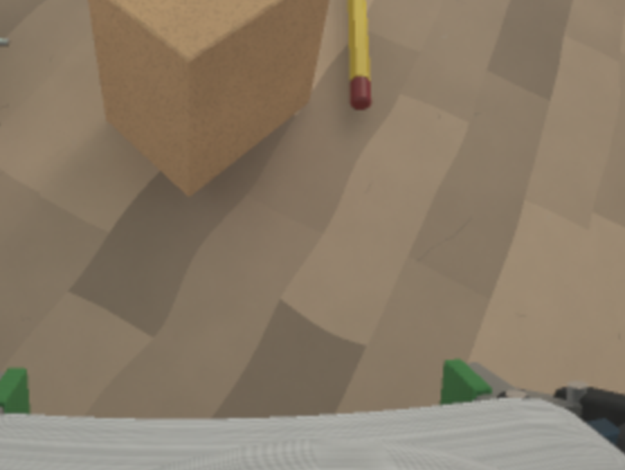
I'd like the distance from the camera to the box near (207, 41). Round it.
~19 centimeters
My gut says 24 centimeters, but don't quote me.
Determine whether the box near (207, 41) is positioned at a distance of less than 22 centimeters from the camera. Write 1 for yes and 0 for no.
1
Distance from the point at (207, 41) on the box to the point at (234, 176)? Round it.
~8 centimeters
